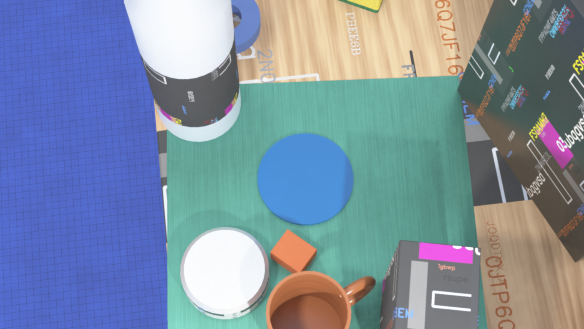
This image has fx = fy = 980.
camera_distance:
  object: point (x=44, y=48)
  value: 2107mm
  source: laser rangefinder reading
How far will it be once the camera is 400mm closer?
1707mm
